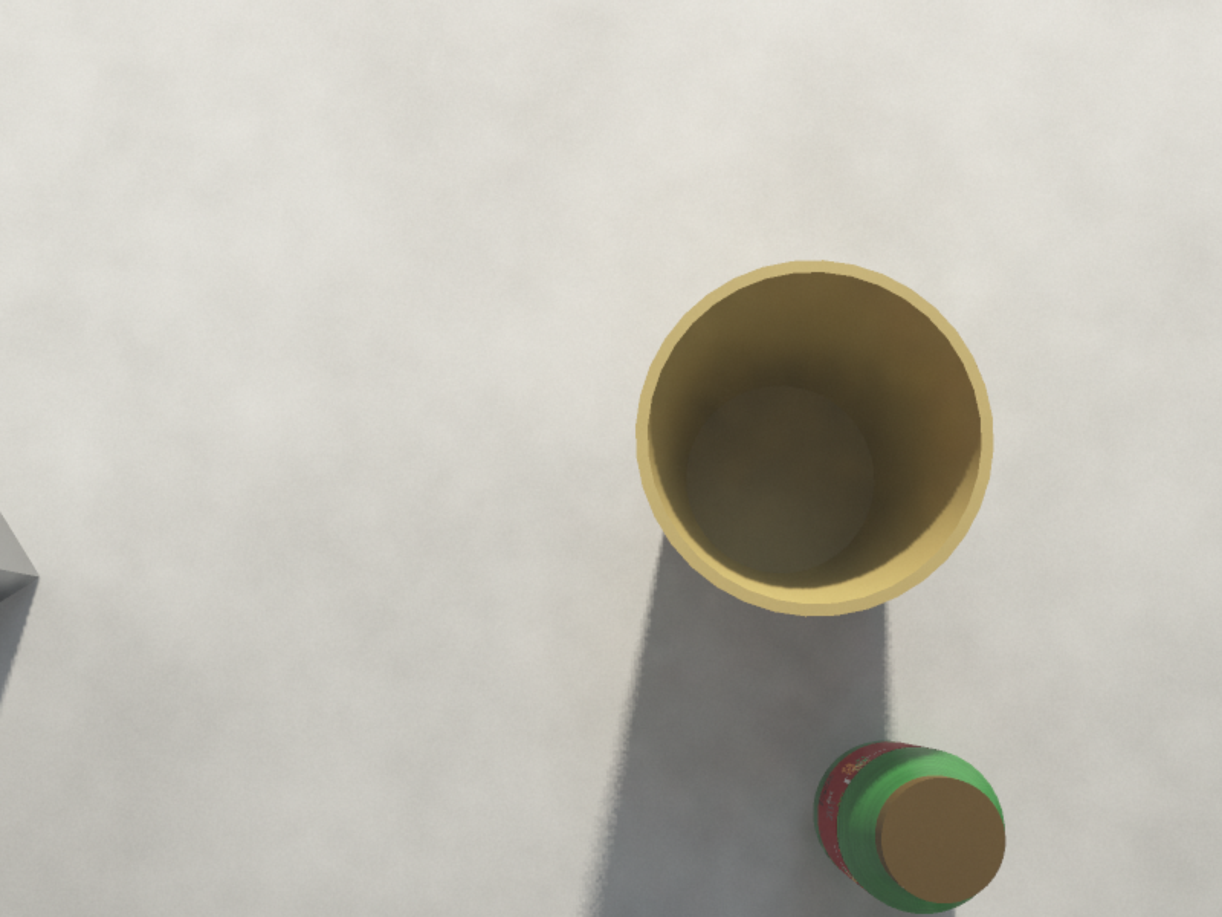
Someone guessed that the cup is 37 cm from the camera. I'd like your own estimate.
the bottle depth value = 53 cm
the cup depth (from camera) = 65 cm
